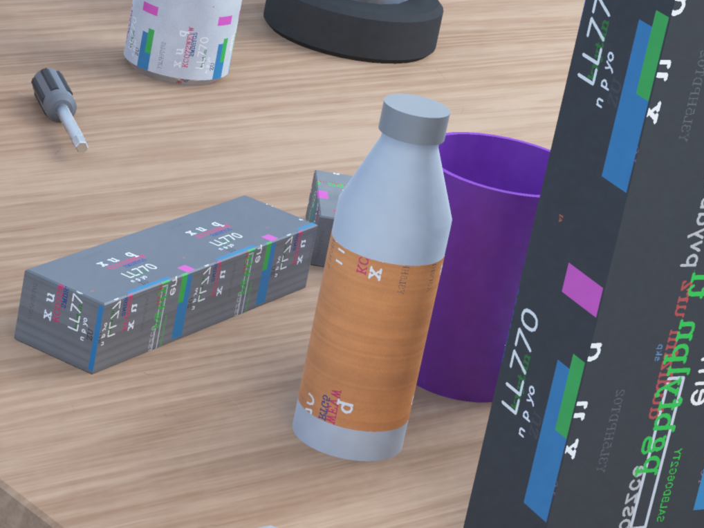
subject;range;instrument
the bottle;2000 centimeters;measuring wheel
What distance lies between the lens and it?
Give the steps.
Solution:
2000 centimeters can't be right, so I'll go by the picture.
Actual size ≈ 16.8 cm
Edges: (342, 457), (419, 96)
Size in pixels = √((419 − 342)² + (457 − 96)²) = 369 px
Focal length ≈ 2660 px
Depth = focal length × actual size ÷ size in pixels = 2660 × 16.8 ÷ 369 = 121.1 cm
